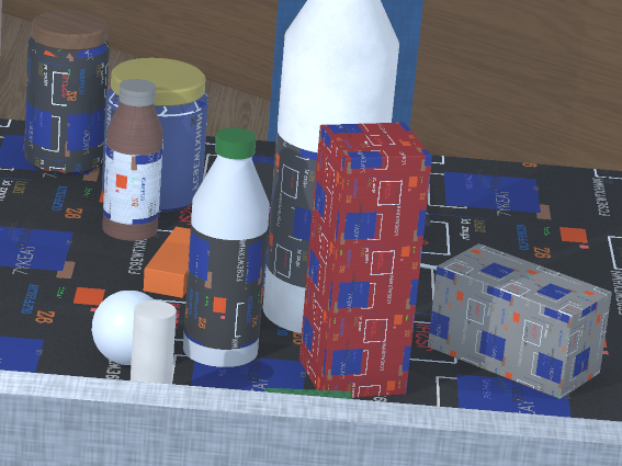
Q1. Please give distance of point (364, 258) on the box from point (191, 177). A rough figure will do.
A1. 0.4 meters

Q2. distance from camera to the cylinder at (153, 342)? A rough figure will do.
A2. 1.8 meters

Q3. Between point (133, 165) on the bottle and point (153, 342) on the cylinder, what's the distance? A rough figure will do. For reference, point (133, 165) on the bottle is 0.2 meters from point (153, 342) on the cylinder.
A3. 0.2 meters

